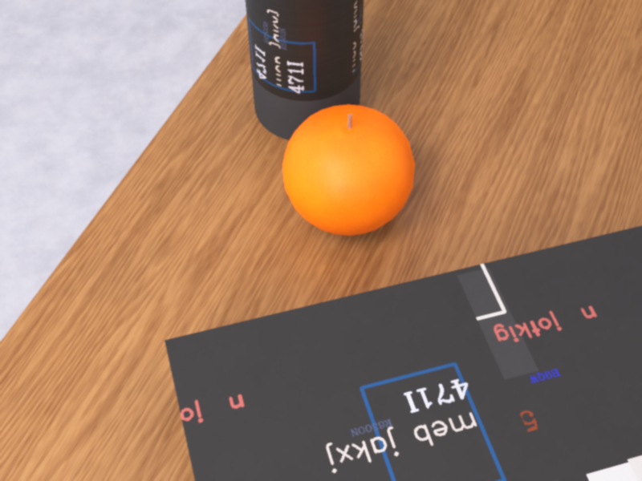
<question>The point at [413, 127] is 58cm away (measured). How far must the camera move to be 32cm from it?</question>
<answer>Going by the figure you gave, it's 26cm.</answer>
